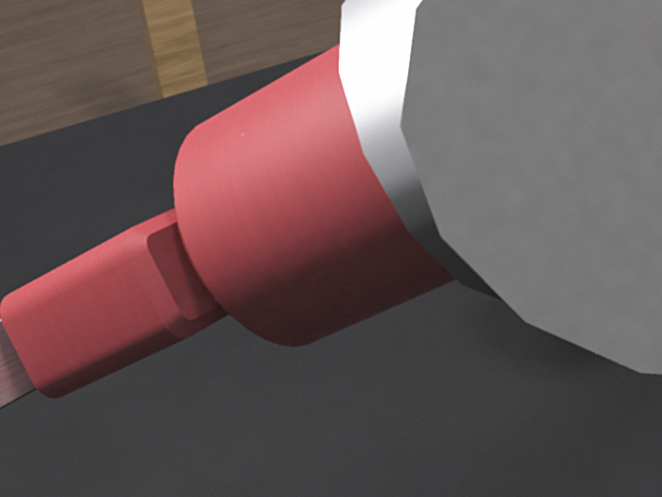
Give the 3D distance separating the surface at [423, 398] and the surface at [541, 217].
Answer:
Around 36.8 cm.
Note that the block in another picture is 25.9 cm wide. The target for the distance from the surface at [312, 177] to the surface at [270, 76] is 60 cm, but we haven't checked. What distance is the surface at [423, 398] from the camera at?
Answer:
Around 66.1 cm.
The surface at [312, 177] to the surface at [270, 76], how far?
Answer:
Around 60.6 cm.
